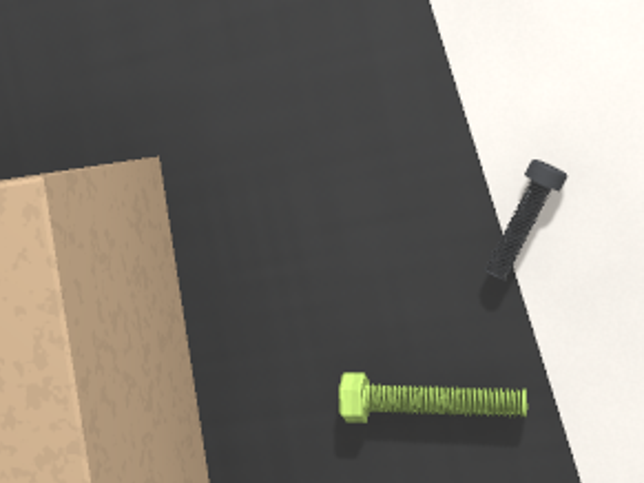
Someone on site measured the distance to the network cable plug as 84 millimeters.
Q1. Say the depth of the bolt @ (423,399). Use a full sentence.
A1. Measured from the camera, the bolt @ (423,399) is 276 millimeters away.

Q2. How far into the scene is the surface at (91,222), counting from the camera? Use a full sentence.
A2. Relative to the camera, the surface at (91,222) sits at a depth of 248 millimeters.

